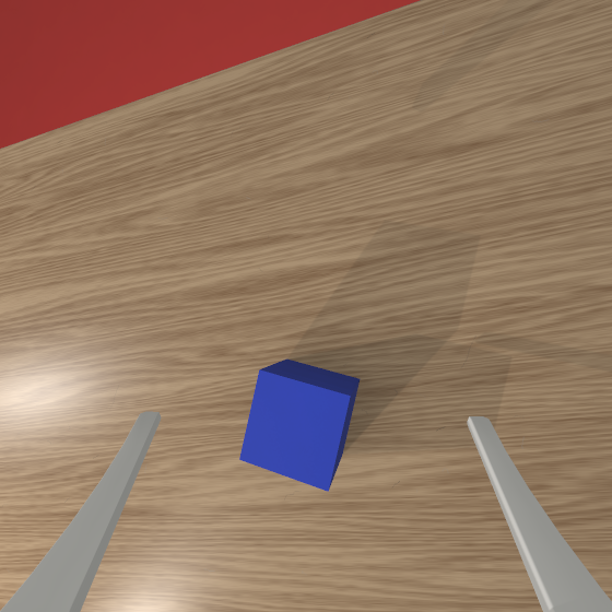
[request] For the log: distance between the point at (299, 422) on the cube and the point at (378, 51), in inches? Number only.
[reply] 7.3
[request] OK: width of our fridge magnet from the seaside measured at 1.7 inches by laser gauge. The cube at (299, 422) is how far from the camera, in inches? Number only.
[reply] 5.8
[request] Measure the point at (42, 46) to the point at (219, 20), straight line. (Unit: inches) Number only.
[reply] 25.8
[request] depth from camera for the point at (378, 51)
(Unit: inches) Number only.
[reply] 7.3
